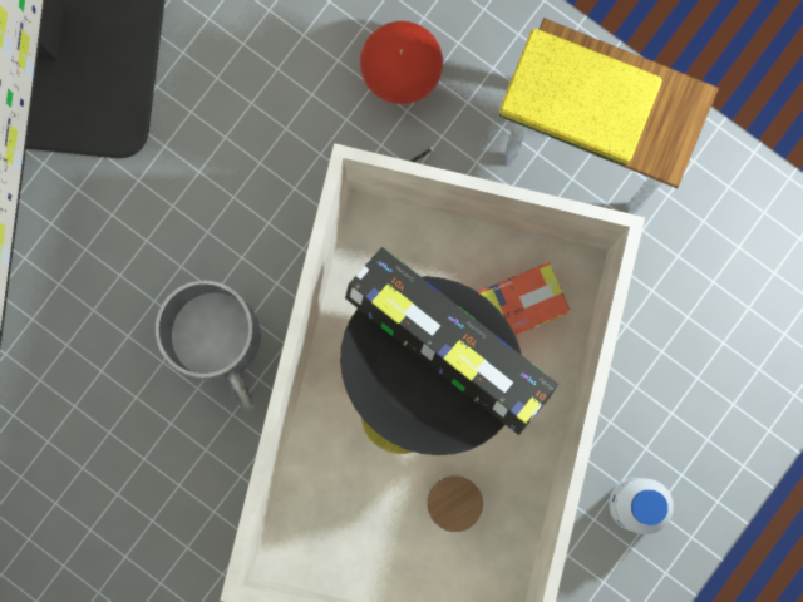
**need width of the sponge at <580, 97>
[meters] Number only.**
0.07

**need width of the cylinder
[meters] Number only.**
0.05

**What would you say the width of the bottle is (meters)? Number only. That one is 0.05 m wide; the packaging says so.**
0.05

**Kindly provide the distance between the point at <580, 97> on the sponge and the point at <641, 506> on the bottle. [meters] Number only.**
0.38

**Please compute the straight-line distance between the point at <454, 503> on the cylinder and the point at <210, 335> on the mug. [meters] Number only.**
0.29

